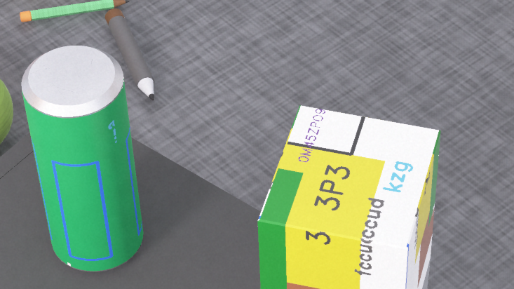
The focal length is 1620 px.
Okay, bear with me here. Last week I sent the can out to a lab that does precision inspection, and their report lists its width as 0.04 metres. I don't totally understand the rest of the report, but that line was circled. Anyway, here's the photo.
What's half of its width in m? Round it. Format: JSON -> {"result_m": 0.02}
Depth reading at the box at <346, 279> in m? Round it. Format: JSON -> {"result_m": 0.57}
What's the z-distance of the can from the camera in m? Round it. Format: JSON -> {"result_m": 0.66}
